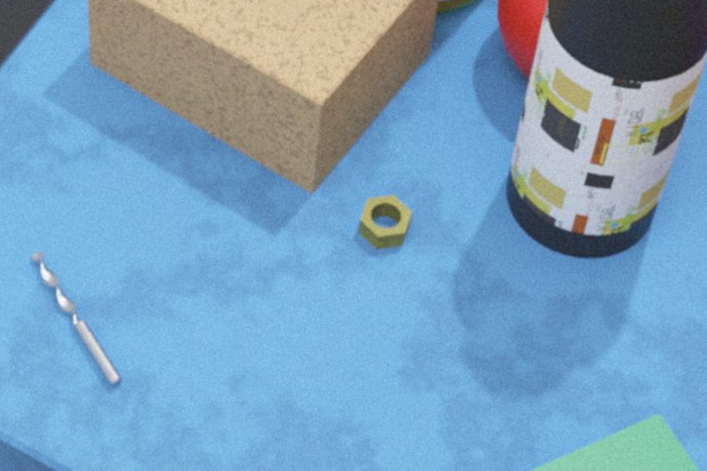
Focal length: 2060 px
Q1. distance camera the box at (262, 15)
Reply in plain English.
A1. It's 71.2 centimetres away.

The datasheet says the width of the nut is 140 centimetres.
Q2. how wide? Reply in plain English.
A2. It looks closer to 1.7 centimetres, so I'd double-check that 140 centimetres.

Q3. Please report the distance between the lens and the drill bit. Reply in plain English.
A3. It's roughly 69.1 centimetres from the lens.

